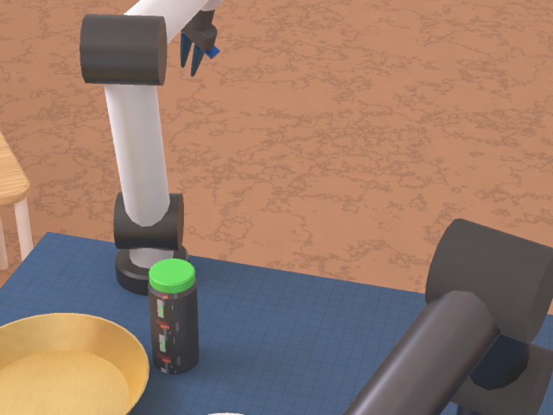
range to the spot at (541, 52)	3994 millimetres
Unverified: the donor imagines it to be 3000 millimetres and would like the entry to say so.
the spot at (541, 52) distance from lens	3994 millimetres
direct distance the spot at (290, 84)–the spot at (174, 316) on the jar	2570 millimetres
